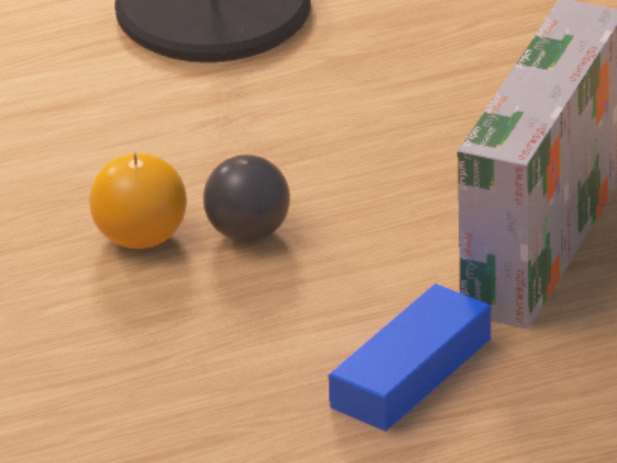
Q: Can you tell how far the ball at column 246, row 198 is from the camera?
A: roughly 3.88 metres
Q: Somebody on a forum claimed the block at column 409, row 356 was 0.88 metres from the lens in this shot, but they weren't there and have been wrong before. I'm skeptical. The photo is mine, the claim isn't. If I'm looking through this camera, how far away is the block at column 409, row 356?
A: roughly 3.73 metres
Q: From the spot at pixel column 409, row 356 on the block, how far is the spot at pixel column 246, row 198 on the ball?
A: roughly 0.22 metres
